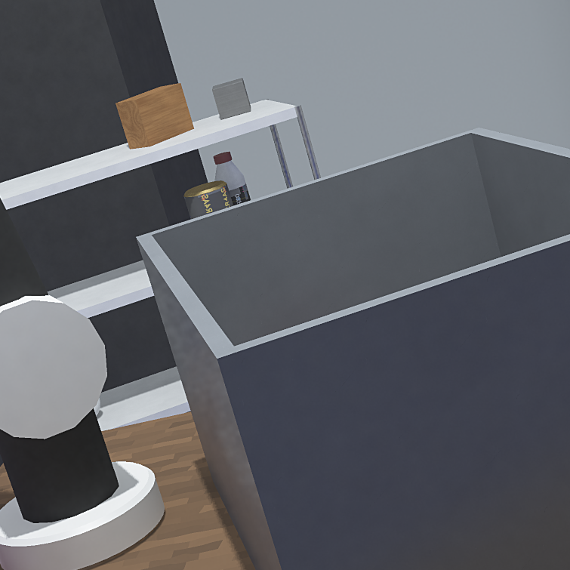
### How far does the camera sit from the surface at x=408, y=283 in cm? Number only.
114

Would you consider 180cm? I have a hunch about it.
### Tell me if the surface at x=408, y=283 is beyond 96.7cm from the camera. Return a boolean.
True

